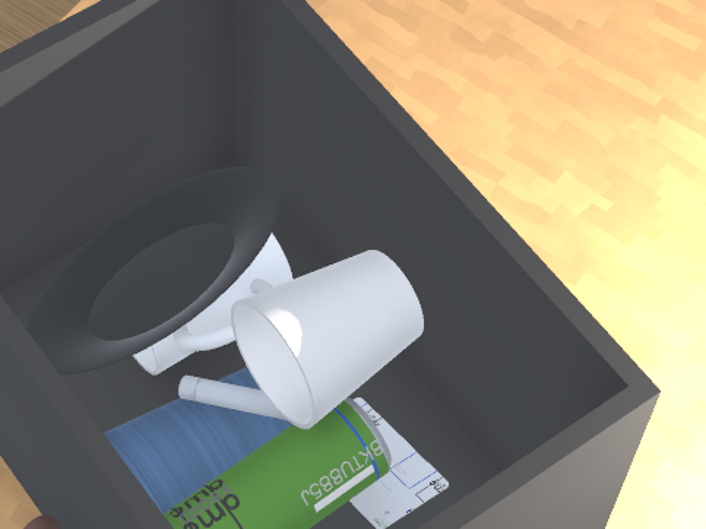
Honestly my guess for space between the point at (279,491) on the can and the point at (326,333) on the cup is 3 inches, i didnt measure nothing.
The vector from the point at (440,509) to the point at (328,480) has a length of 6 inches.
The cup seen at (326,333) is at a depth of 40 inches.
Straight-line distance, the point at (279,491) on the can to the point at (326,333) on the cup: 4 inches.
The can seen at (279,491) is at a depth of 41 inches.
